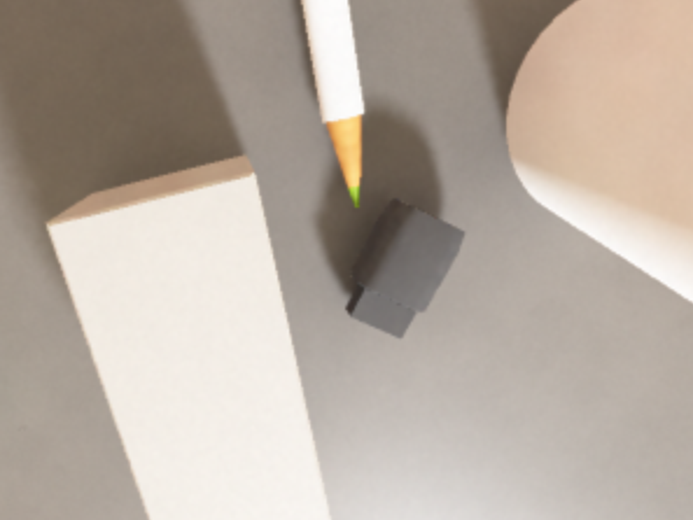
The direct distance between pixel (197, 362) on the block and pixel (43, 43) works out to 0.094 m.
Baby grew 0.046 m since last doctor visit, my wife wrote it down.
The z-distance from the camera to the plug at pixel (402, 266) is 0.172 m.
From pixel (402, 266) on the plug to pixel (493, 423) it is 0.071 m.
